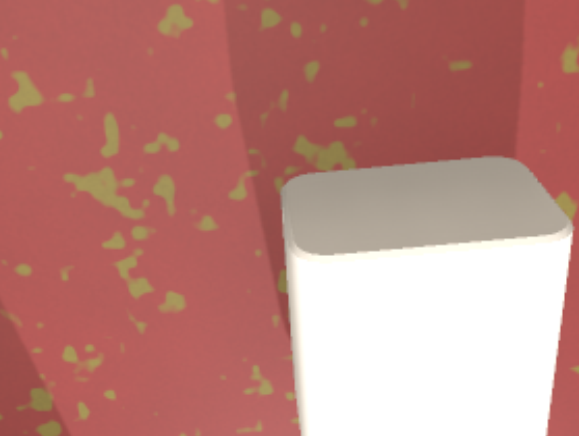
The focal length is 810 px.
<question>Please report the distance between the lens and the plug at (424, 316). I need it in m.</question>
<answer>0.103 m.</answer>
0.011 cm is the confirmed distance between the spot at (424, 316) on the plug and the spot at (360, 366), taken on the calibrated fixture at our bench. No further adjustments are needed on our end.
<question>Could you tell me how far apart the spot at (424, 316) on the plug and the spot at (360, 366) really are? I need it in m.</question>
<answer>About 0.011 m, going by the photo. Is 0.011 cm a typo?</answer>
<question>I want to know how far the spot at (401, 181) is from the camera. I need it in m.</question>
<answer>0.115 m.</answer>
